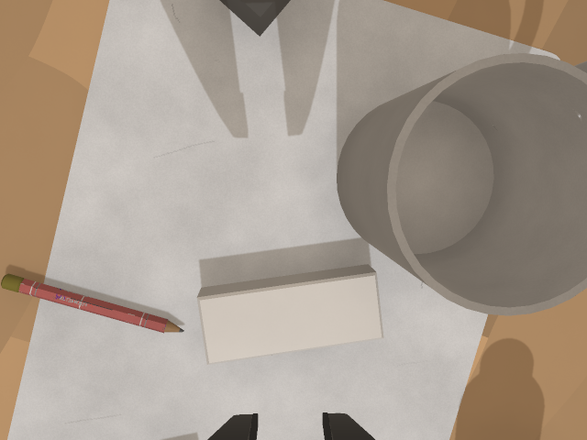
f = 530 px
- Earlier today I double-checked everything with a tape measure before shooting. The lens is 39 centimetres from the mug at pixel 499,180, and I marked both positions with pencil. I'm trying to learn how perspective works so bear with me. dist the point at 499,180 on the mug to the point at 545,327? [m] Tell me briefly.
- It comes to 0.13 meters.
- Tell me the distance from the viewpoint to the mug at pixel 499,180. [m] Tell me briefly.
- That's given as 0.39 meters.
